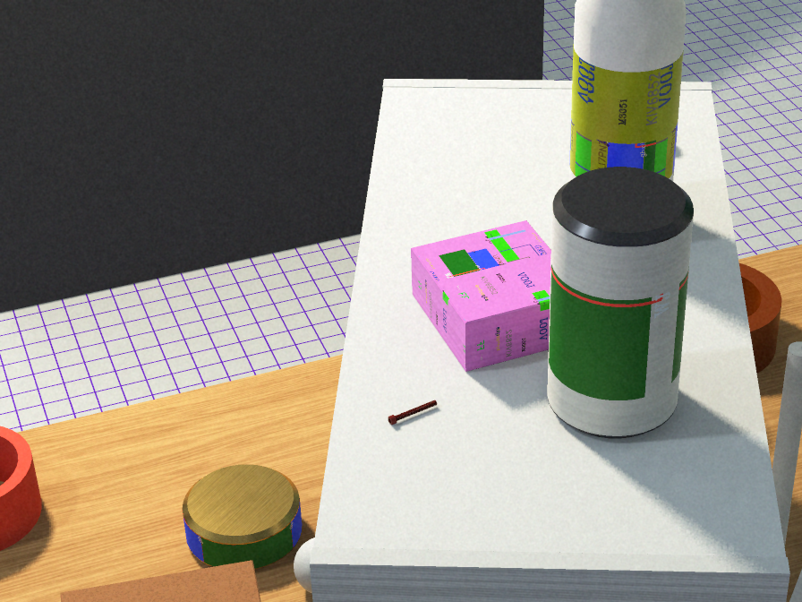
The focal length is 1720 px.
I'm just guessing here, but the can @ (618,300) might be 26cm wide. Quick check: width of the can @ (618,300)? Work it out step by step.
Depth ≈ 82.4 cm
Edge pixels: (550, 300), (685, 304)
Size in the image = √((685 − 550)² + (304 − 300)²) = 135 px
Physical size = depth × size in the image / focal length = 82.4 × 135 / 1720 = 6.5 cm
